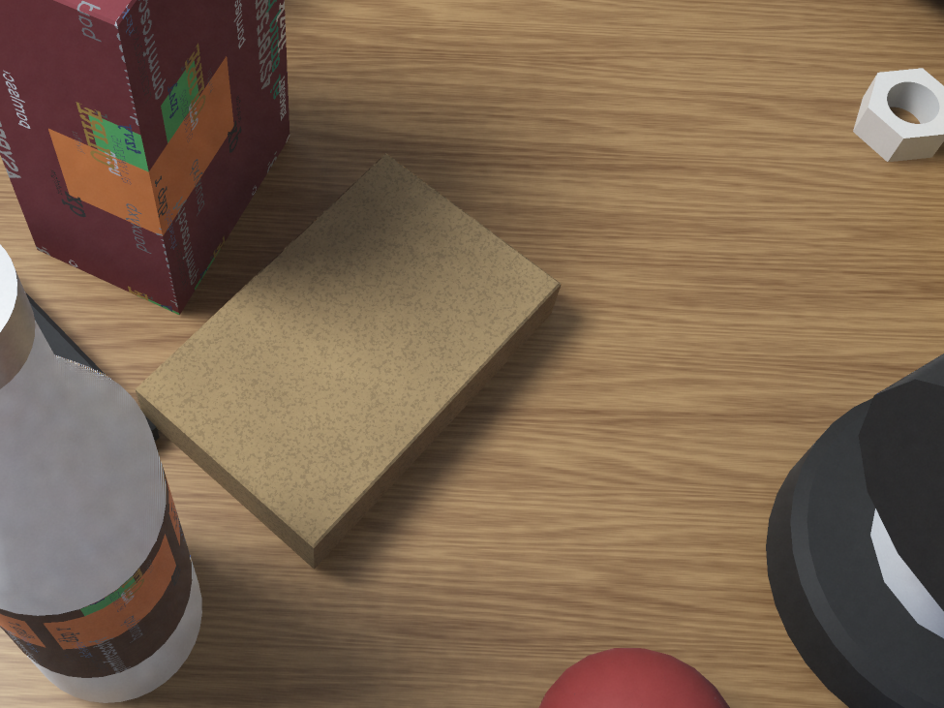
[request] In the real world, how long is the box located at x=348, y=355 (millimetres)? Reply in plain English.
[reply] It's 134 mm long.
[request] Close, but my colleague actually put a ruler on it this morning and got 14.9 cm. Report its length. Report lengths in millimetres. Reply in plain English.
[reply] From what you told me, 149 mm.
